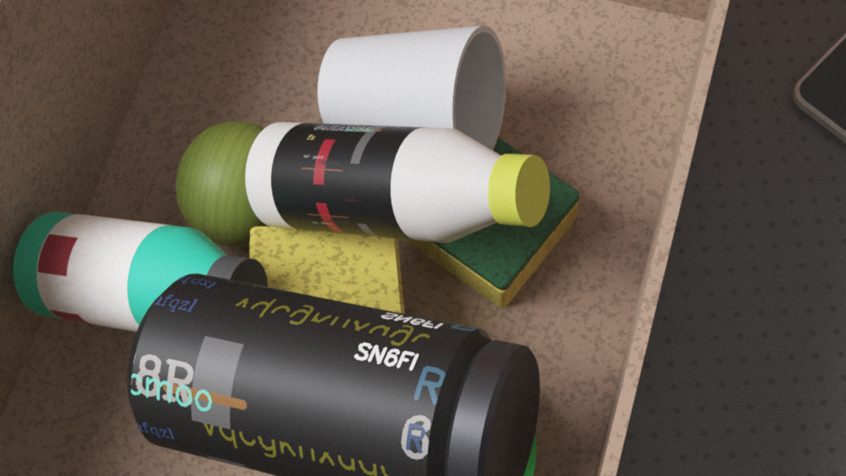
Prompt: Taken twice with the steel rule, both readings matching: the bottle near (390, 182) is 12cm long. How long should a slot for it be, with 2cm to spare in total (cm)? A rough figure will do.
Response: 14

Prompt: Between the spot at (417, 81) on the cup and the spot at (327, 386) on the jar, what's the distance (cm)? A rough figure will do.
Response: 17

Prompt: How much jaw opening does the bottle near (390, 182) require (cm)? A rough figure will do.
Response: 4

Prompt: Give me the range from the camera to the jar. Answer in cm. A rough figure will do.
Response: 42

